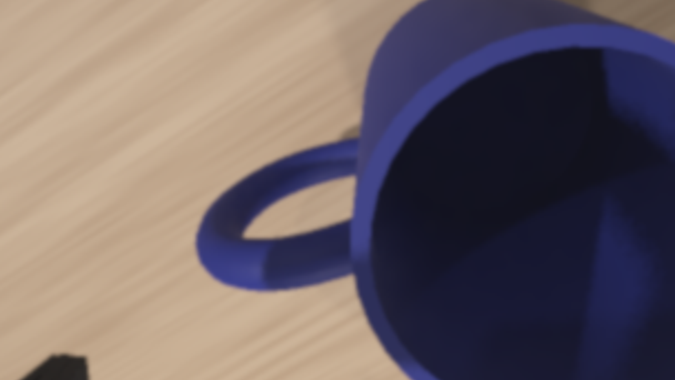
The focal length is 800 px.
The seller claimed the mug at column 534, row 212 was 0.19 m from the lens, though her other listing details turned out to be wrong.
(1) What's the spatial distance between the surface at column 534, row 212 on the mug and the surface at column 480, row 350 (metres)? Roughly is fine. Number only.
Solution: 0.08
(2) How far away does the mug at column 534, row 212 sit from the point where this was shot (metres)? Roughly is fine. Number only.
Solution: 0.22
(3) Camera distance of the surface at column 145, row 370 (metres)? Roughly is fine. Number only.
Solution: 0.26
